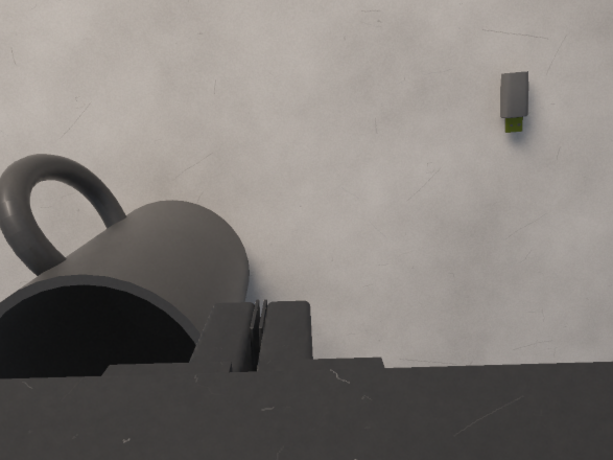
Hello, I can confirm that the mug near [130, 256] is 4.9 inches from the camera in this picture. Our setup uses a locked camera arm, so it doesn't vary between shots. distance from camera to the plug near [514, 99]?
Measured from the camera, the plug near [514, 99] is 7.3 inches away.

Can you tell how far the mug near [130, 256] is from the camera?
The distance between the lens and the mug near [130, 256] is 4.9 inches.

